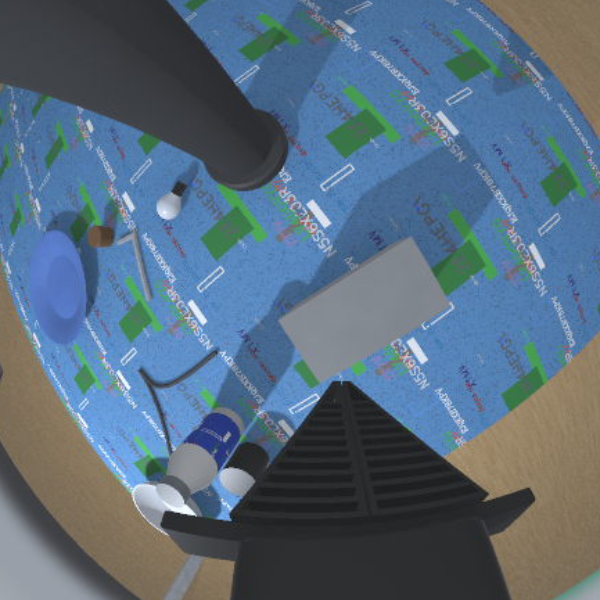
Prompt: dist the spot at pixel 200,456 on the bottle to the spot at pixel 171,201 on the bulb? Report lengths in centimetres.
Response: About 25.9 cm.

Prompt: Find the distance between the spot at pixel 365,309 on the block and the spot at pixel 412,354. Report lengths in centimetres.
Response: About 11.6 cm.

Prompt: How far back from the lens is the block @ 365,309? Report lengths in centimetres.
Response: About 21.2 cm.

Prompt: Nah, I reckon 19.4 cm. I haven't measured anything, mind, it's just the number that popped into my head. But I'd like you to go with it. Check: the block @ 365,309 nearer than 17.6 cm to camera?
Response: No.

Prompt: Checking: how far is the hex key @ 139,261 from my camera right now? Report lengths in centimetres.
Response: About 32.6 cm.

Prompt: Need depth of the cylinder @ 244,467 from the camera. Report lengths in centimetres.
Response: About 29.3 cm.

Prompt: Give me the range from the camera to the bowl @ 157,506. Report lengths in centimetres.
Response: About 38.5 cm.

